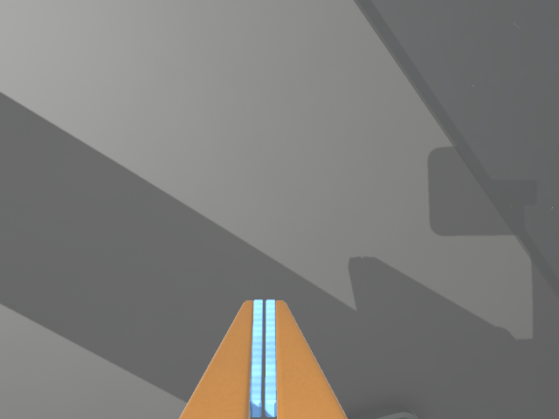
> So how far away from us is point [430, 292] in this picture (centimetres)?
roughly 23.2 cm
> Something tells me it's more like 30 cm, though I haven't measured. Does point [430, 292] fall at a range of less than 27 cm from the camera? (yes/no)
yes
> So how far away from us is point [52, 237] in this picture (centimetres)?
roughly 20.4 cm
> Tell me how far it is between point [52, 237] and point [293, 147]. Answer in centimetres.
roughly 10.7 cm
